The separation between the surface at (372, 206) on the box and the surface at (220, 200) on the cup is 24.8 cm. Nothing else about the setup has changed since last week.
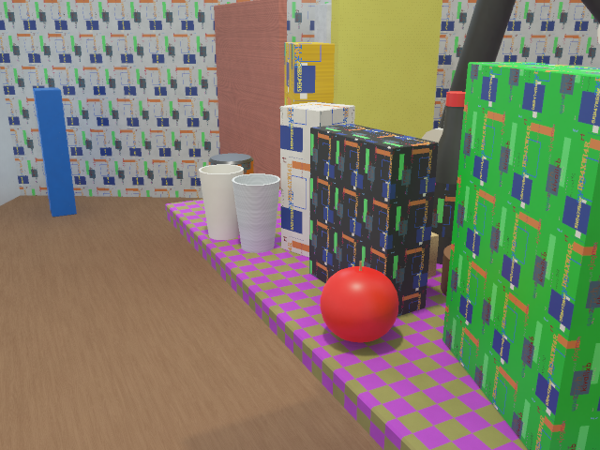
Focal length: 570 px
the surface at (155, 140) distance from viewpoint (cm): 318
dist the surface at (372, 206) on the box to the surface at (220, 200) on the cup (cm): 24.8
